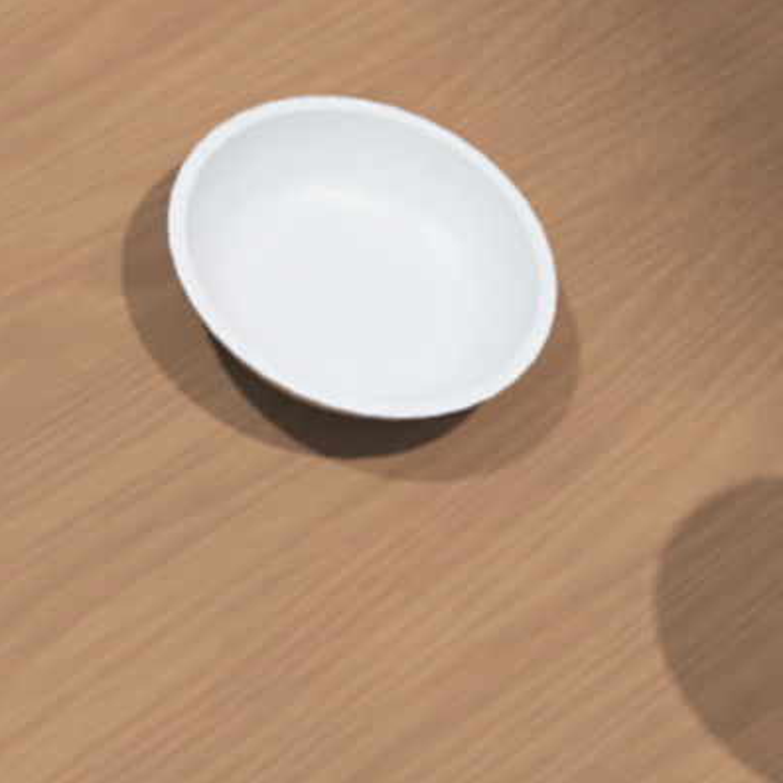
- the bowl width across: 77 mm.
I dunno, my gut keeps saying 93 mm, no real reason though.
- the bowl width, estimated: 77 mm.
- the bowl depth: 642 mm.
